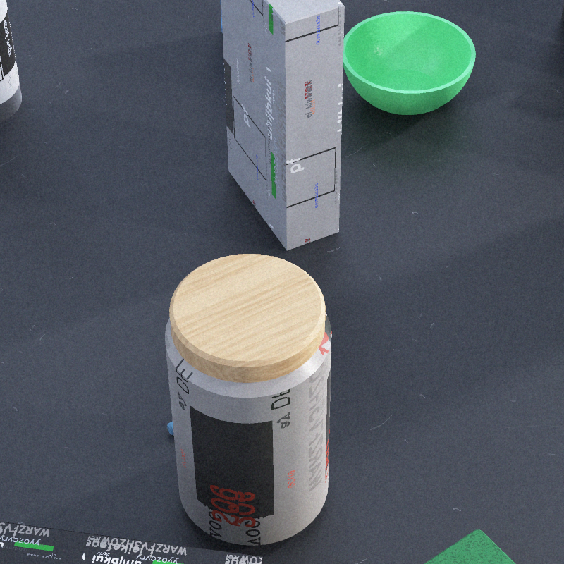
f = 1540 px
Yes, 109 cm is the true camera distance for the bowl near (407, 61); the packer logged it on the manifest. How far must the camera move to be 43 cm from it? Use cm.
66 cm
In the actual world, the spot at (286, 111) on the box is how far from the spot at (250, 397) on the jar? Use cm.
22.7 cm
